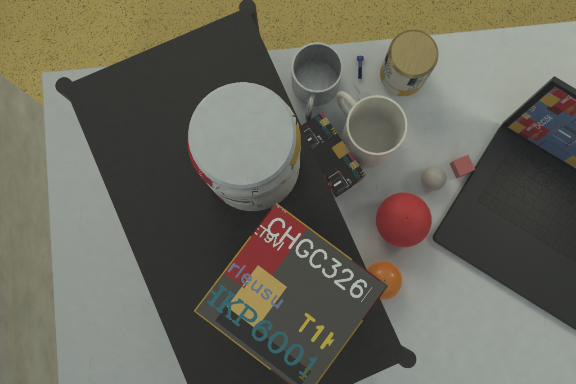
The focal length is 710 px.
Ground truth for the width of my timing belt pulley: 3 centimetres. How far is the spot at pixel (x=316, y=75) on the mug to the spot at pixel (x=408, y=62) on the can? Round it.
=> 17 centimetres
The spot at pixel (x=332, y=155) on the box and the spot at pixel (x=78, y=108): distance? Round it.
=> 54 centimetres
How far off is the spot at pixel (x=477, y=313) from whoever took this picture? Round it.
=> 110 centimetres
